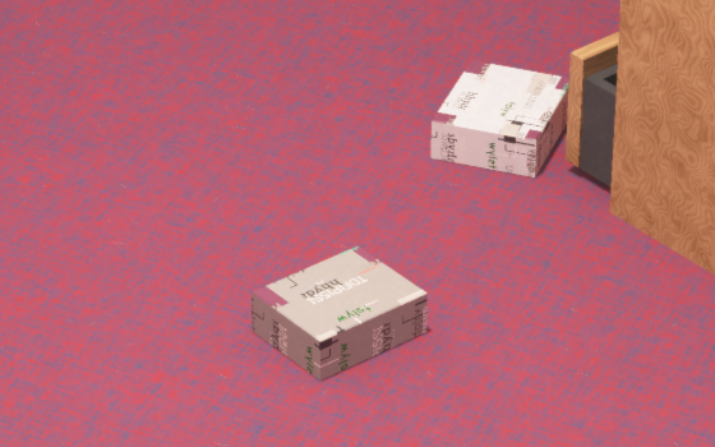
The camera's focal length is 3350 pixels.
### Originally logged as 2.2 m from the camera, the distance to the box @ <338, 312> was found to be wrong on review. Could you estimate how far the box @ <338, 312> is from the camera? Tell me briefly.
1.98 m.

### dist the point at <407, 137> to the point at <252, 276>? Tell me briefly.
0.19 m or so.

